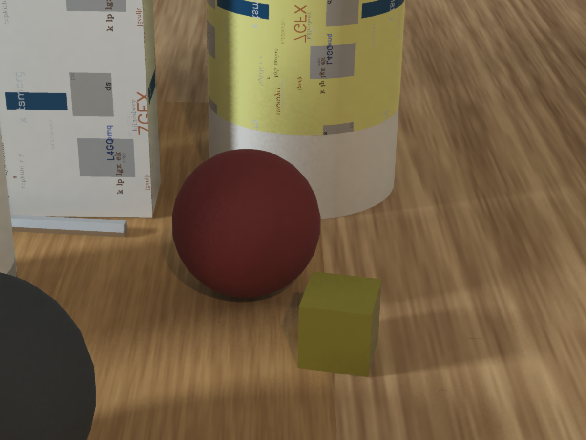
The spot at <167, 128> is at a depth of 0.58 m.
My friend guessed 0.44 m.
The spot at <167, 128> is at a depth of 0.58 m.
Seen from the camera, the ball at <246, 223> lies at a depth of 0.39 m.
